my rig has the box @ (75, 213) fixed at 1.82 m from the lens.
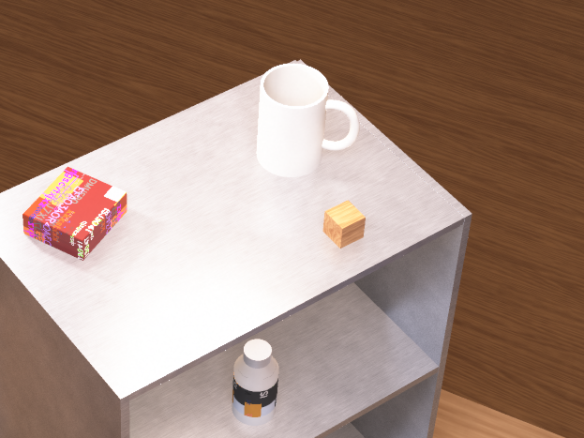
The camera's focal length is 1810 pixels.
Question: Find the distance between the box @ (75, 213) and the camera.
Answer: 1.82 m

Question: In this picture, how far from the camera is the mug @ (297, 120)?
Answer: 1.86 m

